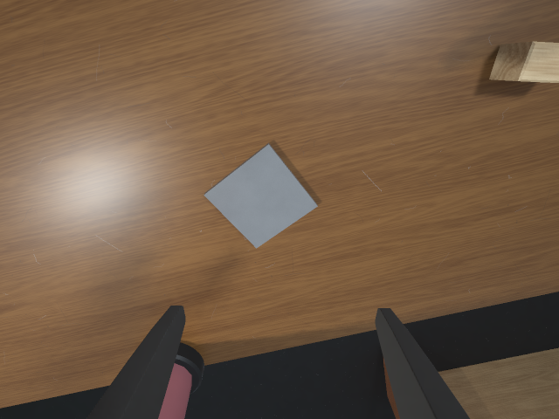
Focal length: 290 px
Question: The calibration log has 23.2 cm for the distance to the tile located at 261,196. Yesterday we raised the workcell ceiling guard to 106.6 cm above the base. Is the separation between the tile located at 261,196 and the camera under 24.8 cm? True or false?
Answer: true

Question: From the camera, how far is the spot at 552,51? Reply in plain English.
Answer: 17.4 cm from the camera.

